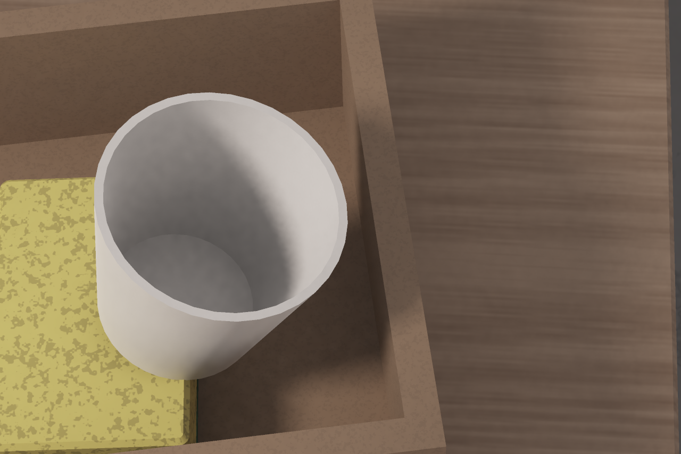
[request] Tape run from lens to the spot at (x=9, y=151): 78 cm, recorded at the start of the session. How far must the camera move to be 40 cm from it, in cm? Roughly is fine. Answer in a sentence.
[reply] It works out to 38 cm.
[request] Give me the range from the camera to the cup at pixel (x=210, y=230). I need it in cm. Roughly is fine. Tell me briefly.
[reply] 70 cm from the camera.
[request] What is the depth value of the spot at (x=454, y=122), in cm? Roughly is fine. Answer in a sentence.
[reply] The depth is 79 cm.
